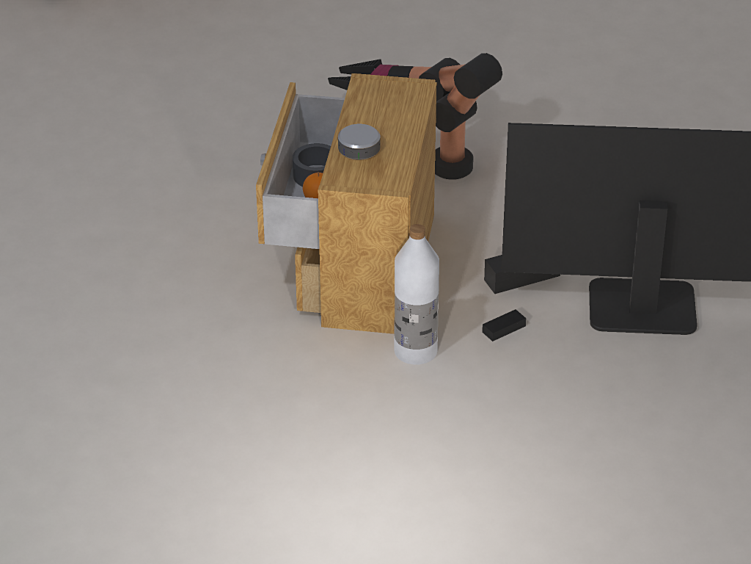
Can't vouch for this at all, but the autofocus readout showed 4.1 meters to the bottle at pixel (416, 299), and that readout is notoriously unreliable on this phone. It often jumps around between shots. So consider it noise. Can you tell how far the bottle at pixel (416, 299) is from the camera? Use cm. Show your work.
Physical span ~ 8.6 cm
Edges: (394, 294), (438, 294)
Apparent span = 438 - 394 = 44 px
Focal length ~ 2060 px
Distance from the camera = focal length * physical span / apparent span = 2060 * 8.6 / 44 = 402.6 cm
